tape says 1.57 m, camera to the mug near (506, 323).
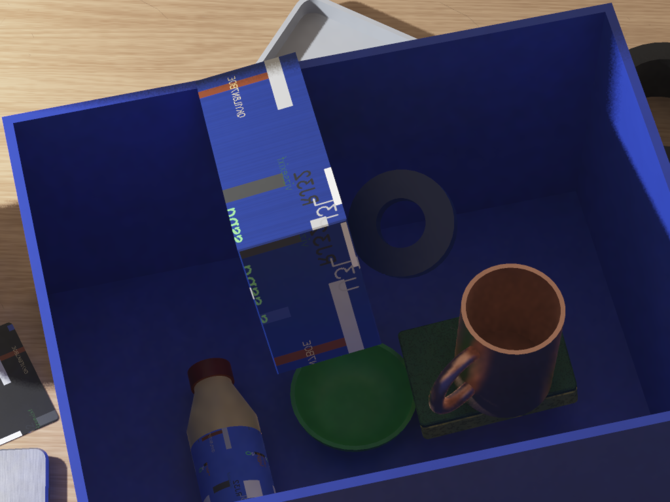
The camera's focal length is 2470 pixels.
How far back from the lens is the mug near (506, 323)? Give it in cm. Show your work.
Distance from the camera ≈ 157.0 cm (from the question)
There's nothing to calculate: the depth is 157.0 cm.
